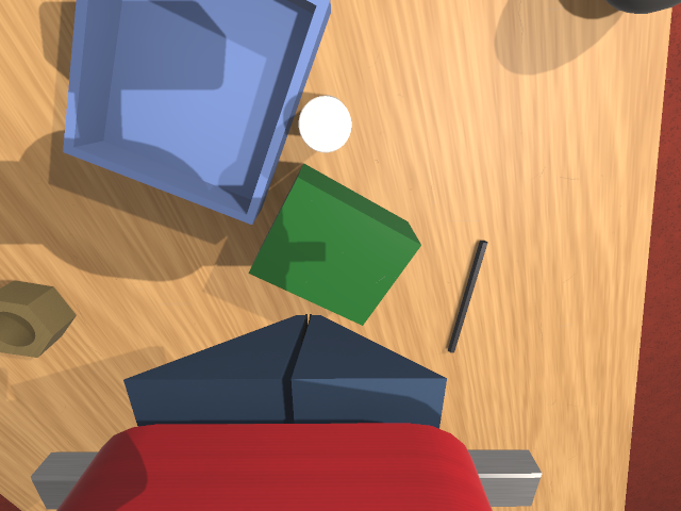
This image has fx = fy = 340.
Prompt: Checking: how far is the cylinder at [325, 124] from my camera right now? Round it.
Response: 0.13m or so.

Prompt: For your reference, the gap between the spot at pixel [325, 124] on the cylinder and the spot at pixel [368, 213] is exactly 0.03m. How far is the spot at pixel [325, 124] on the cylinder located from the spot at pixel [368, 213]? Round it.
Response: The answer is 0.03m.

